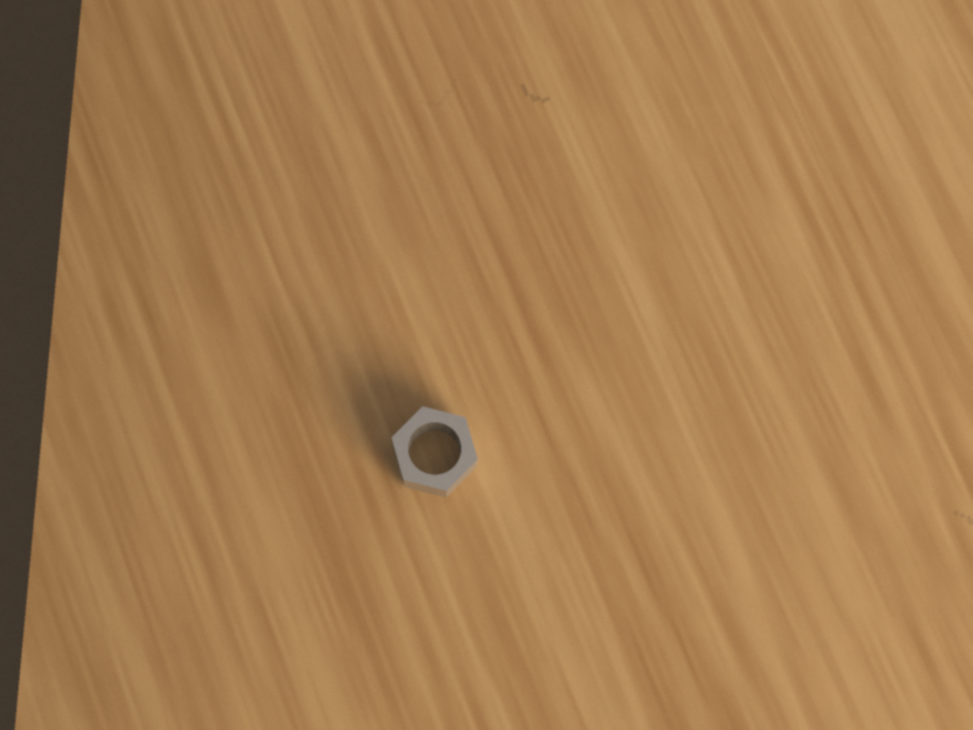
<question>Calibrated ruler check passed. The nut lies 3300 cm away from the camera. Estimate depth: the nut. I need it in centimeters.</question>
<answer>It looks closer to 32.6 cm, so I'd double-check that 3300 cm.</answer>
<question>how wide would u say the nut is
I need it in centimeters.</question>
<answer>roughly 1.4 cm</answer>
